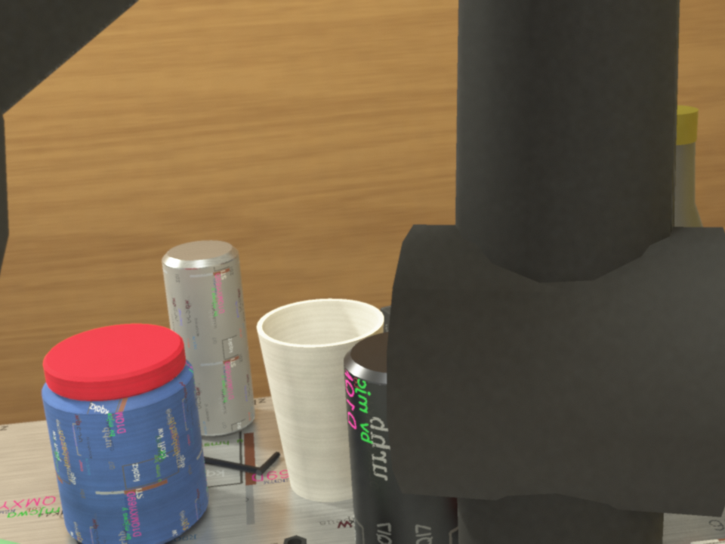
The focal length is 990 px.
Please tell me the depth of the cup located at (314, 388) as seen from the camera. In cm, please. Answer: 58.7 centimetres
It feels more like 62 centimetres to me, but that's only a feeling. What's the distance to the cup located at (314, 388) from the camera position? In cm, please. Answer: 58.7 centimetres
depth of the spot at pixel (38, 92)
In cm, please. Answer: 97.4 centimetres
